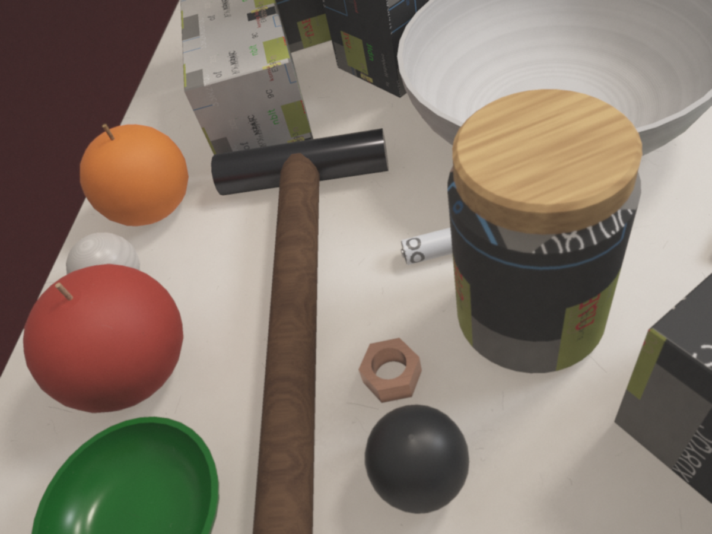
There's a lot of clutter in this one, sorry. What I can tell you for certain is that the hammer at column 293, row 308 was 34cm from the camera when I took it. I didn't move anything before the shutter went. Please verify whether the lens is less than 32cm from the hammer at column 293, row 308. no
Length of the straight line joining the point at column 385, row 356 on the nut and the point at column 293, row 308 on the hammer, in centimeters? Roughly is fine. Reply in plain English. The 3D distance between the point at column 385, row 356 on the nut and the point at column 293, row 308 on the hammer comes to 6cm.
